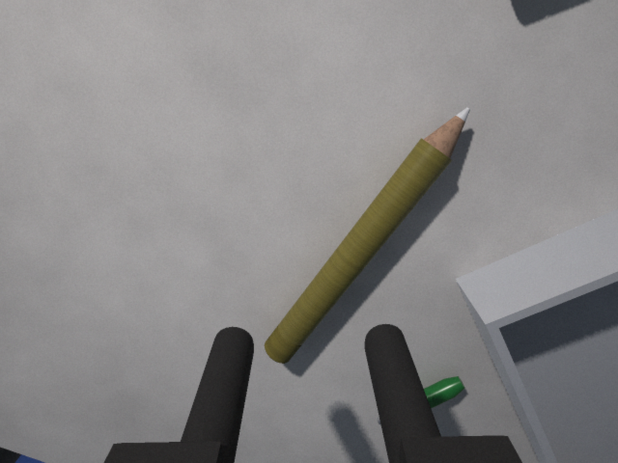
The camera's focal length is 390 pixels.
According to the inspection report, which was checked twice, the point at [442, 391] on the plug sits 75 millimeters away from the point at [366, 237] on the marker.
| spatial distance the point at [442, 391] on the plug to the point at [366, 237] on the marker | 75 millimeters |
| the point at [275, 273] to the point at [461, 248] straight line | 65 millimeters |
